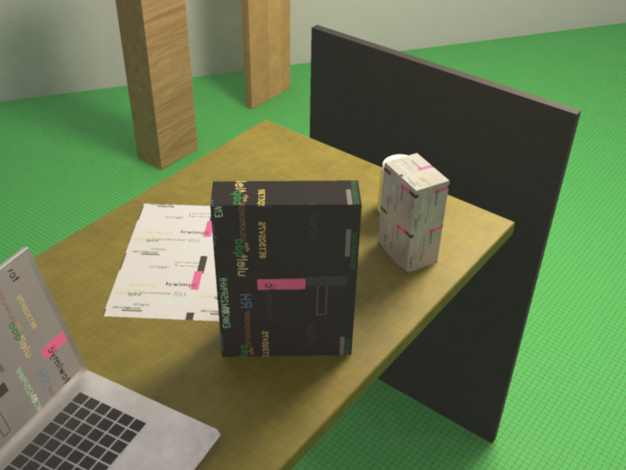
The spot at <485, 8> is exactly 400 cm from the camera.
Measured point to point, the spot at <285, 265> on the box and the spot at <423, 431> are 119 cm apart.
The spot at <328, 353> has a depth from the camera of 117 cm.
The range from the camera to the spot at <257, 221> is 101 cm.
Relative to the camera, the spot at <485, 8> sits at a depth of 400 cm.
